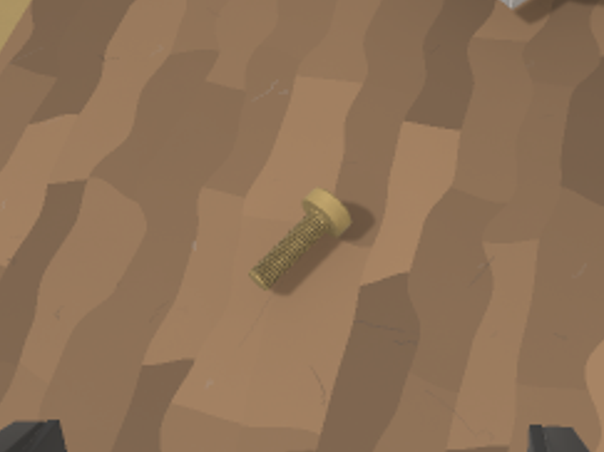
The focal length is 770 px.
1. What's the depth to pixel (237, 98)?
20.7 cm
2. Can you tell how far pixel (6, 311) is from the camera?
18.5 cm
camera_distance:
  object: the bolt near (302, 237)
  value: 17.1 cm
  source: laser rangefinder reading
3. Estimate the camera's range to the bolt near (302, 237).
17.1 cm
